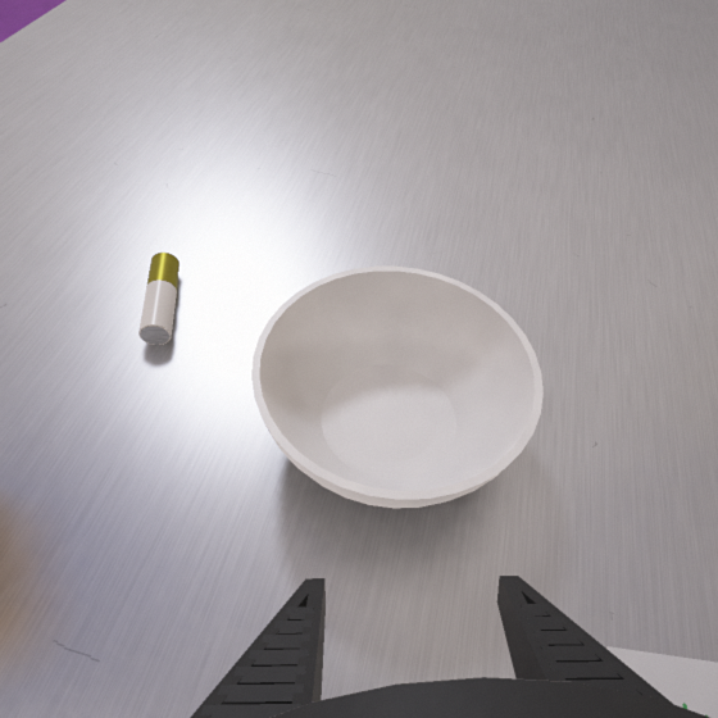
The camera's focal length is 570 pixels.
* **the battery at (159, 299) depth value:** 10.5 in
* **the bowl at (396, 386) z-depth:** 10 in
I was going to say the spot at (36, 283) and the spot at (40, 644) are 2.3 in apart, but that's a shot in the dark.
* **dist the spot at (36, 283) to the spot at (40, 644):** 6.9 in
